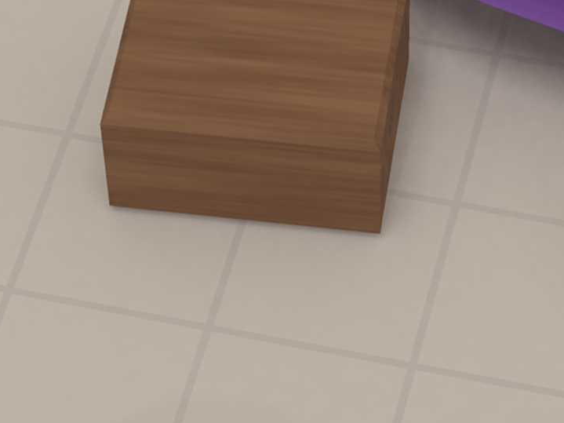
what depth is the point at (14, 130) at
54.6 cm

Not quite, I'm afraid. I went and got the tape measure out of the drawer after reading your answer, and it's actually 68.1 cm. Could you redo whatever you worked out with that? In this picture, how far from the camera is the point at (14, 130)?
68.1 cm

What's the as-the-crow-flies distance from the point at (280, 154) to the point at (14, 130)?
7.2 cm

